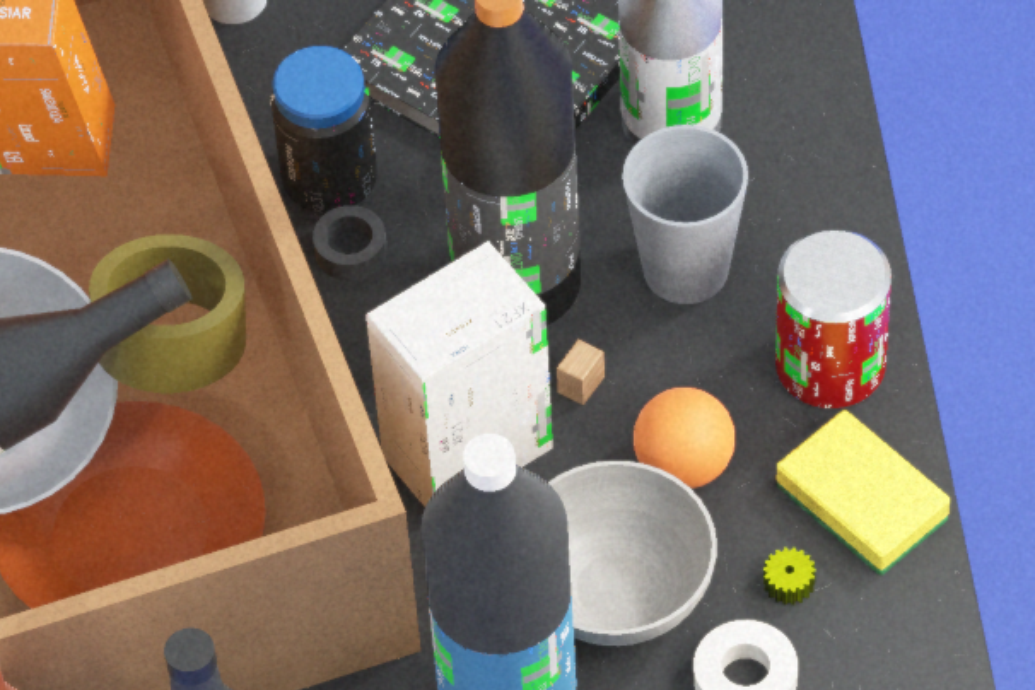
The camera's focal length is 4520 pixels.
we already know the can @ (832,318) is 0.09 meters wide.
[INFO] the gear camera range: 3.72 meters
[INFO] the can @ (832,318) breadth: 0.09 meters
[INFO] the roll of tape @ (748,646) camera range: 3.69 meters
